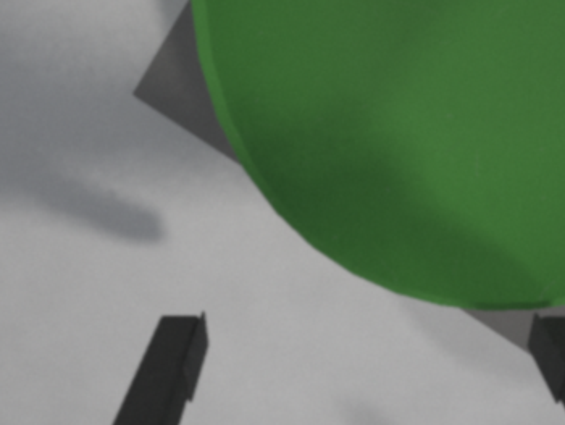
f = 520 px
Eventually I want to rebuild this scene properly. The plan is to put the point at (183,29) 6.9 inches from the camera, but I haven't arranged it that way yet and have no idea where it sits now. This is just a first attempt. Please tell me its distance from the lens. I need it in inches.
6 inches

